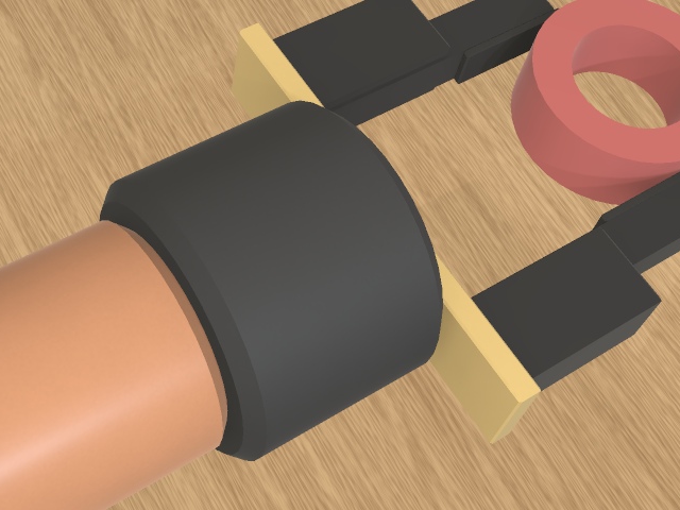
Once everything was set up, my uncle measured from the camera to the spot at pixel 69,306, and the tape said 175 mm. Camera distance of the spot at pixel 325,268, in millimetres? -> 183 mm
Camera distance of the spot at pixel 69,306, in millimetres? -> 175 mm
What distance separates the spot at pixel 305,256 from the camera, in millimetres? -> 182 mm
